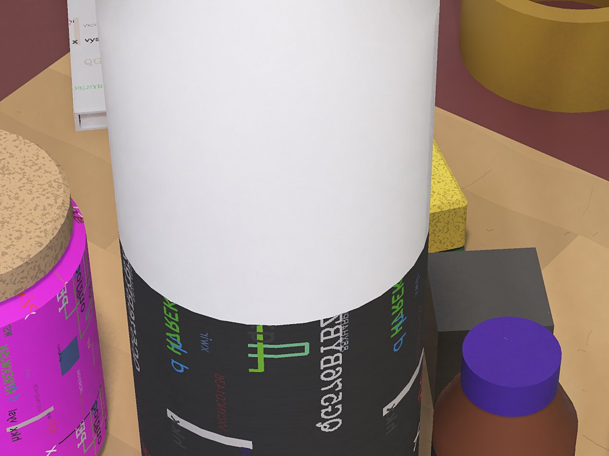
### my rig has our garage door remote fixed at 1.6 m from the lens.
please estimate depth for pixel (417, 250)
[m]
0.5 m

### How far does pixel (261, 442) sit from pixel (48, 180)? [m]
0.129 m

